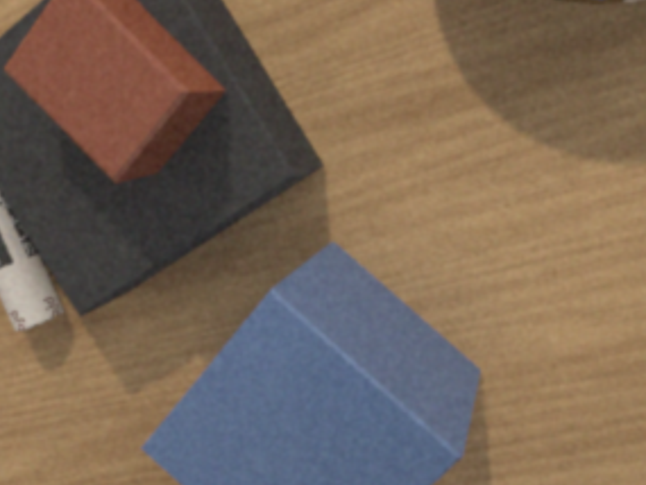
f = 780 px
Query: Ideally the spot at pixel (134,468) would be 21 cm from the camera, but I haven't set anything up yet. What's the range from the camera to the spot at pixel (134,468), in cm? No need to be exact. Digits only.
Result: 23
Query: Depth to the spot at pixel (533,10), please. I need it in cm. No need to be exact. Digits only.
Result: 18
